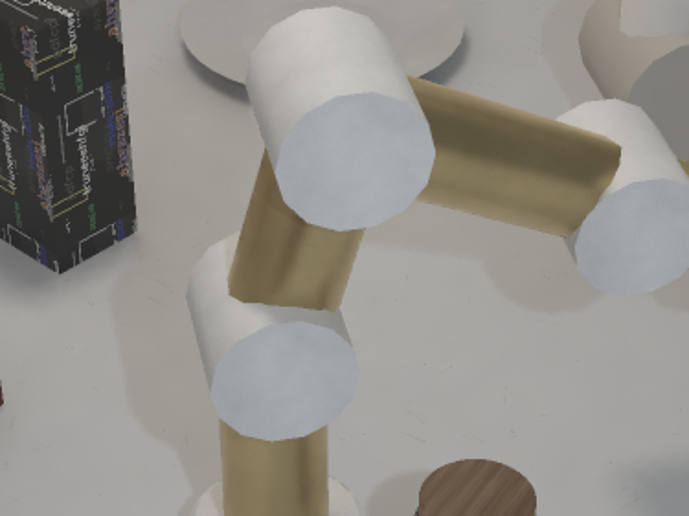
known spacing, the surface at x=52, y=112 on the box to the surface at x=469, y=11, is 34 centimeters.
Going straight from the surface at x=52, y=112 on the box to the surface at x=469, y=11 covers 34 centimeters.
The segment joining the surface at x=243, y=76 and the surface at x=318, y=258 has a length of 41.3 centimeters.
